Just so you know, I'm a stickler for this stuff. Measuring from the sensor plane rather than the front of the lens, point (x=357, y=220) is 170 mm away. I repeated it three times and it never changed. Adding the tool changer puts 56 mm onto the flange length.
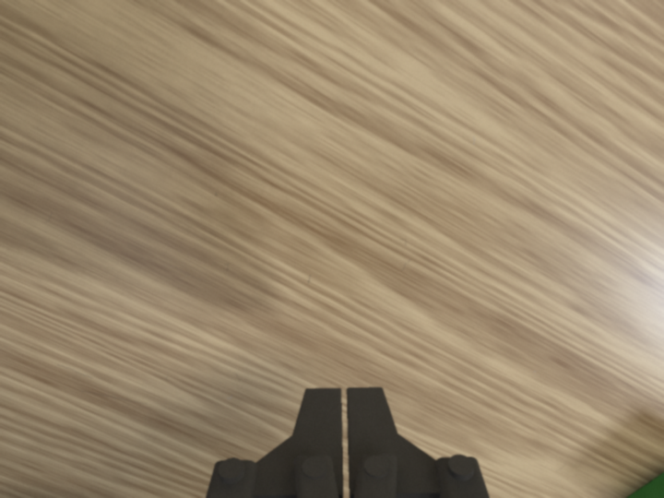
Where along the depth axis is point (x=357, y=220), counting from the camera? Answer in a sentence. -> It's 170 mm away.
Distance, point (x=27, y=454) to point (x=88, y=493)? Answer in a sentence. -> I get 31 mm.
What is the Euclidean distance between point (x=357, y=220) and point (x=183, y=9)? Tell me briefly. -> Straight line: 80 mm.
